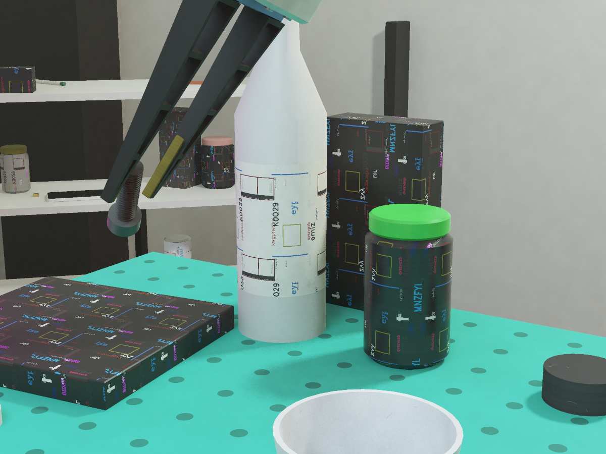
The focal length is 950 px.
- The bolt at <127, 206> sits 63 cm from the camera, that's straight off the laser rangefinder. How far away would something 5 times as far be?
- 315 cm
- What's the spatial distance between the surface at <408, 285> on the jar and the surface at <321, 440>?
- about 29.3 cm
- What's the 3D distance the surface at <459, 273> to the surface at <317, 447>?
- about 359.4 cm
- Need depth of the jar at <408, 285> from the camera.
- about 86.5 cm
